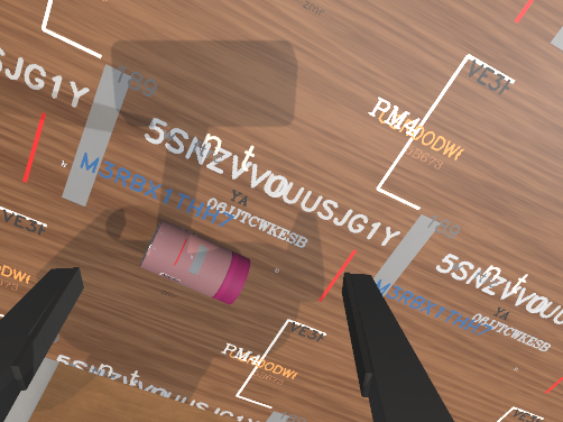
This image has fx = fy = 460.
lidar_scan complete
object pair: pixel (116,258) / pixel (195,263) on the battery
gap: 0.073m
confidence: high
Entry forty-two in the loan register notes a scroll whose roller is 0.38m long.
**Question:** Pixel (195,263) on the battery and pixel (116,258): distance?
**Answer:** 0.073m

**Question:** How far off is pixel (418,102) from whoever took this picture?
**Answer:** 0.276m

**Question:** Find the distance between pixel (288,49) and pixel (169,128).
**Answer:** 0.087m

